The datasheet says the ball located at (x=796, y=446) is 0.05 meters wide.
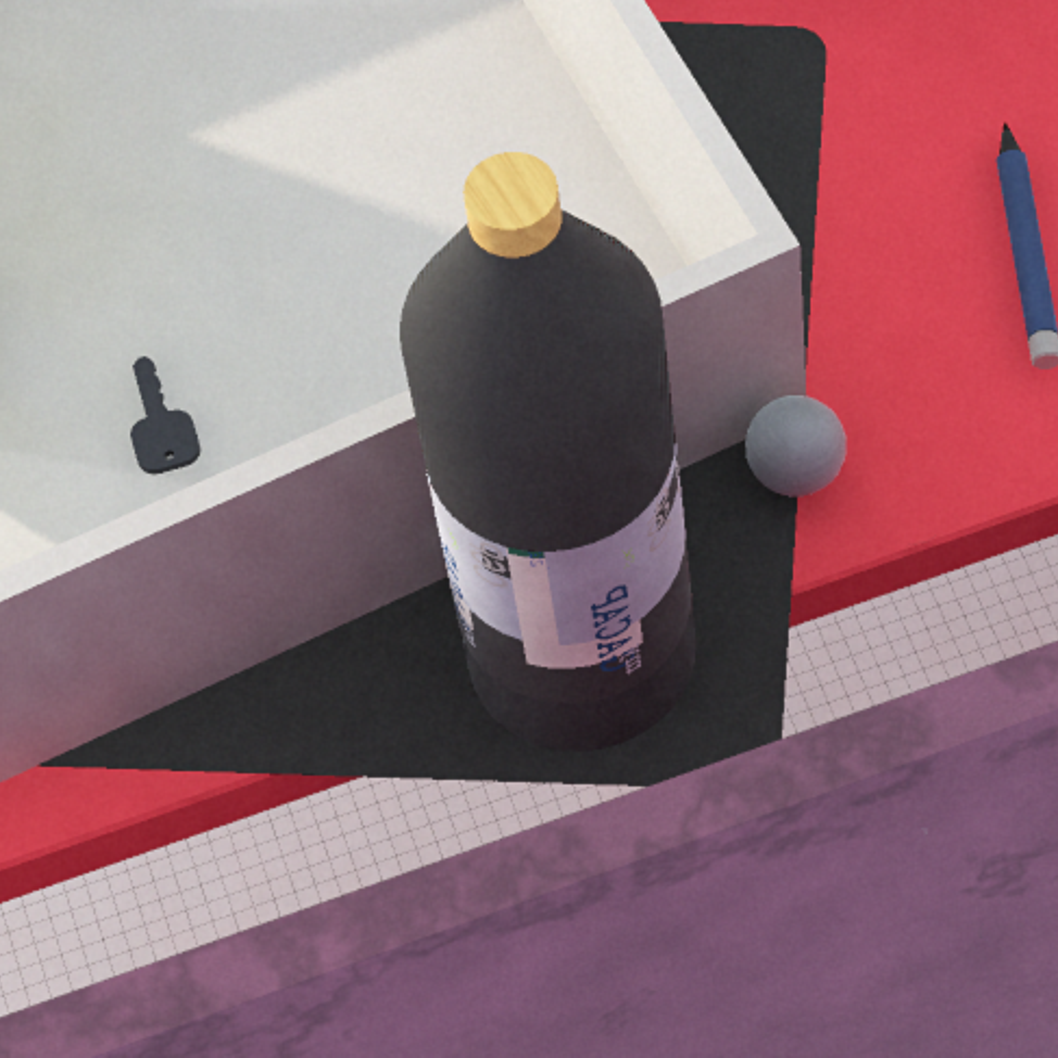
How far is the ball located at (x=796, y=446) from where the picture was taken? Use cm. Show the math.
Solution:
Real span ≈ 5.0 cm, as given
Endpoints: (760, 480), (831, 409)
Span in the image = √((831 - 760)² + (480 - 409)²) = 100 px
Focal length ≈ 3810 px
Depth = focal length · real span / span in the image = 3810 · 5.0 / 100 = 190.5 cm
